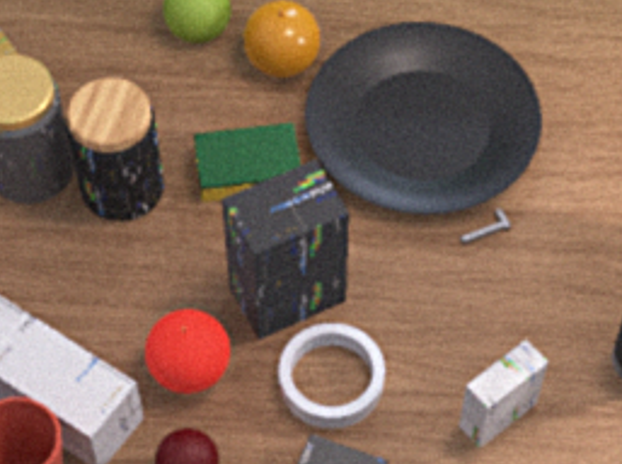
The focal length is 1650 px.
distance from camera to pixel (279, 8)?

1.65 m.

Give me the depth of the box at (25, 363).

1.44 m.

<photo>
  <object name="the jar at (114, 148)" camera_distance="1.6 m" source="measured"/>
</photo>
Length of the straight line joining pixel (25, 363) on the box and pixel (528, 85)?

0.62 m.

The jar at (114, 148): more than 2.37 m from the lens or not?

No.

